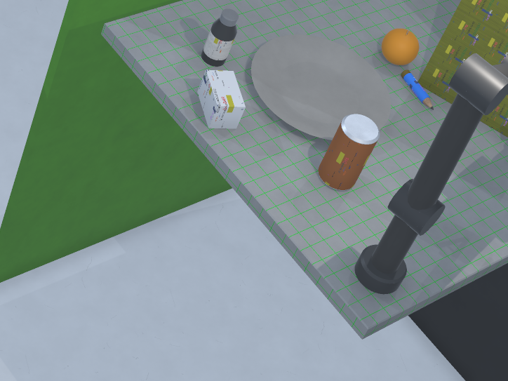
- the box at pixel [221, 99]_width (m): 0.07
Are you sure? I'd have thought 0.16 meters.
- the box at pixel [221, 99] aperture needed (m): 0.07
